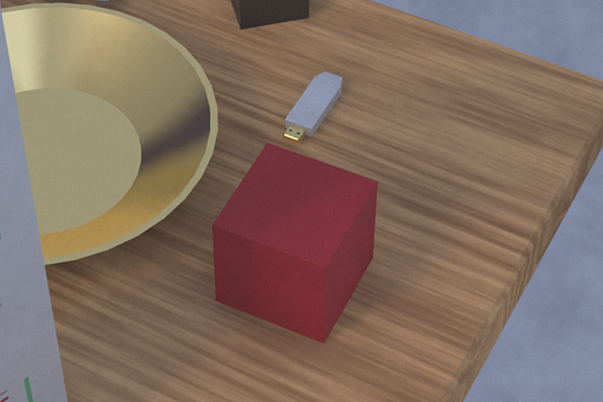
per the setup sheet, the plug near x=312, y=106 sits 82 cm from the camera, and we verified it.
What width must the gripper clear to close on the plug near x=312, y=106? Approx. 1.7 cm
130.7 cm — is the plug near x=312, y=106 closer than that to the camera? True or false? True
